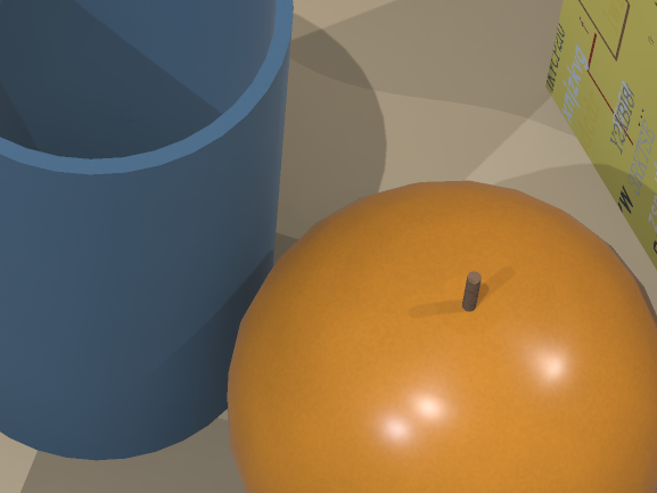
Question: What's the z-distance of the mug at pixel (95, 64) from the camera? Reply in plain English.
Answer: 25.1 inches or so.

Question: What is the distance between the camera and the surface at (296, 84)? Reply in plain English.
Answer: About 27.1 inches from the camera.

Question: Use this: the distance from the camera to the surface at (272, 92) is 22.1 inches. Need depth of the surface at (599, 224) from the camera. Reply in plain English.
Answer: 26.6 inches from the camera.

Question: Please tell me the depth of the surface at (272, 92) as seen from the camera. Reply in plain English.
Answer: The stated value is 22.1 inches.

